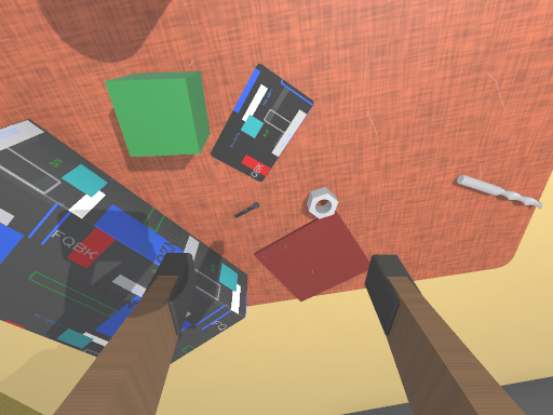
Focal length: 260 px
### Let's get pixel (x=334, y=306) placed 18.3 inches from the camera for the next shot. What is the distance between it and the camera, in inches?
around 14.2 inches

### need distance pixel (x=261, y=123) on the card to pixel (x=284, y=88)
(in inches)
around 1.3 inches

